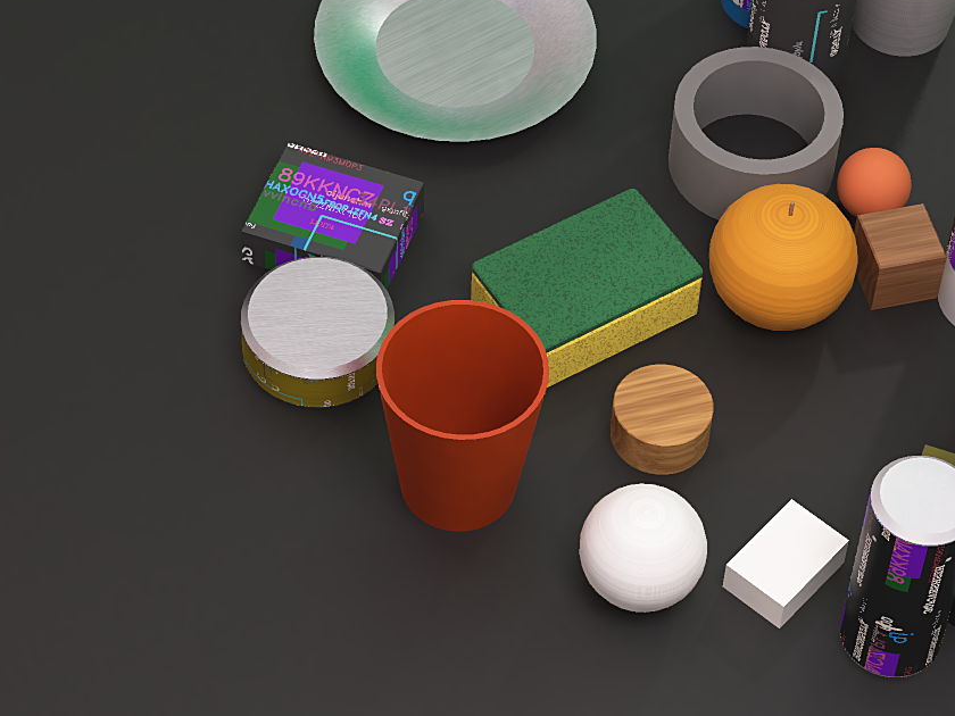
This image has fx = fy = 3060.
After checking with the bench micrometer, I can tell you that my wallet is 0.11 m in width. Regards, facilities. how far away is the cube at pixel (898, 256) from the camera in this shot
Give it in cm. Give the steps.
Real size ≈ 4.8 cm
Edge pixels: (858, 263), (943, 248)
Size in pixels = √((943 - 858)² + (263 - 248)²) = 86 px
Depth = focal length × real size / size in pixels = 3060 × 4.8 / 86 = 170.8 cm
